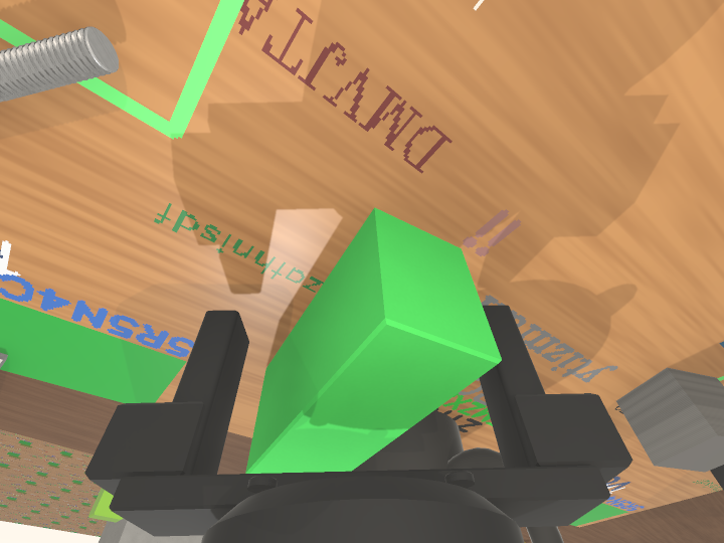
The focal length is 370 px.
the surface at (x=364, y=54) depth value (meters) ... 0.077
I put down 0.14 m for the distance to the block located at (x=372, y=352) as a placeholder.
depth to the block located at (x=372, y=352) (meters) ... 0.078
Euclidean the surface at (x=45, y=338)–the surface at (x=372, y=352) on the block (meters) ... 0.133
